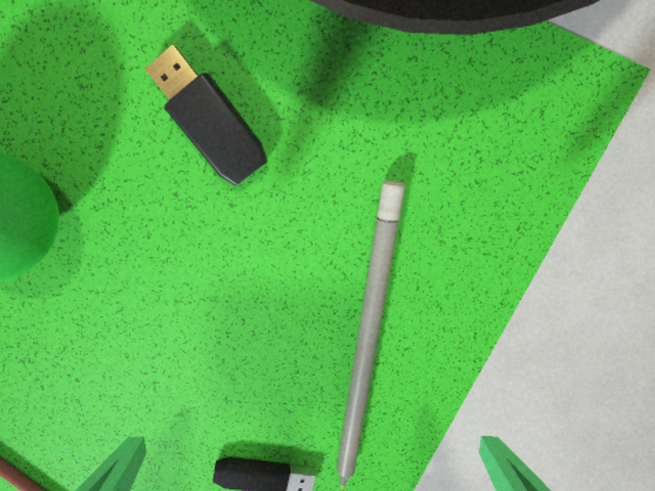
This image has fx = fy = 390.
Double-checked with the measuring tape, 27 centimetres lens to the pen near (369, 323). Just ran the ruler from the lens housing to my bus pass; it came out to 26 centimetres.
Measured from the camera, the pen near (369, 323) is 27 centimetres away.
